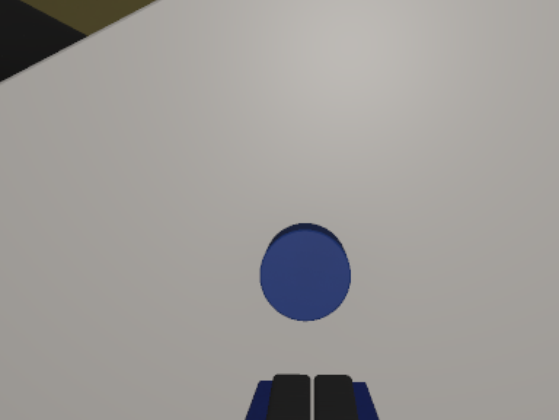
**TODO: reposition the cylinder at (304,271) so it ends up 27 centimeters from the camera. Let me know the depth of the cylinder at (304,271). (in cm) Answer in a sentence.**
The cylinder at (304,271) sits 29.5 centimeters from the camera.

